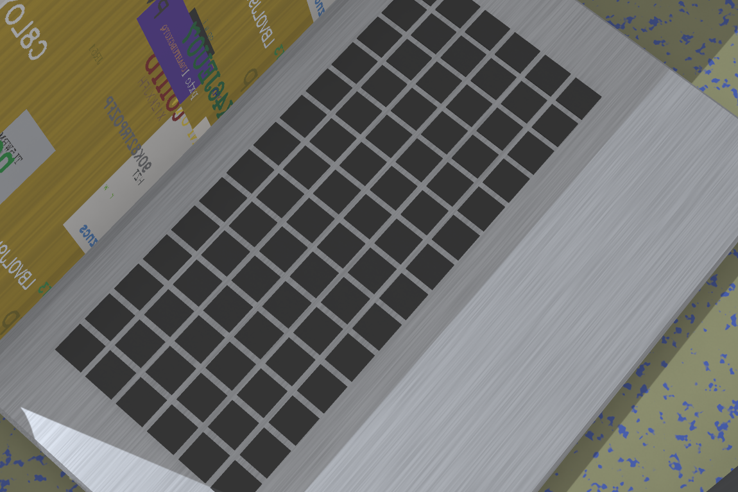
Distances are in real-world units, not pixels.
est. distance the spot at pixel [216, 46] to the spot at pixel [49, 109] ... 9.3 centimeters.
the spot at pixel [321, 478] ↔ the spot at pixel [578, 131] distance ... 20.7 centimeters.
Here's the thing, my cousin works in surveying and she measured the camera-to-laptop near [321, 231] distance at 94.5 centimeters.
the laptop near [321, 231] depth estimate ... 94.5 centimeters.
